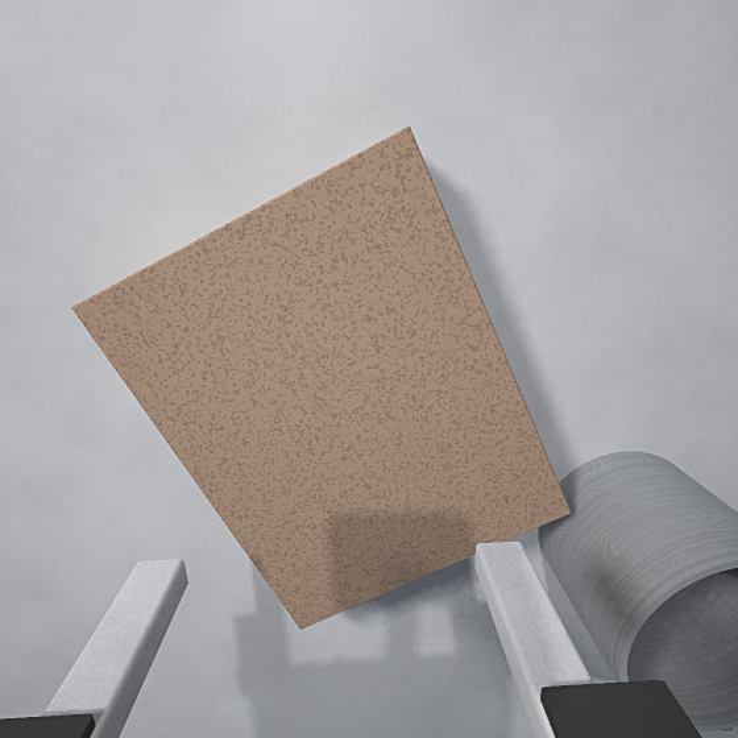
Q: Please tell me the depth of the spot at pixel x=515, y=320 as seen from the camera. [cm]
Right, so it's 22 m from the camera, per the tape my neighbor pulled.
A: I think there's been a mix-up: it looks like 21.9 centimeters, not 22 m.
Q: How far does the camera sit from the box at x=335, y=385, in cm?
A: roughly 19.4 centimeters
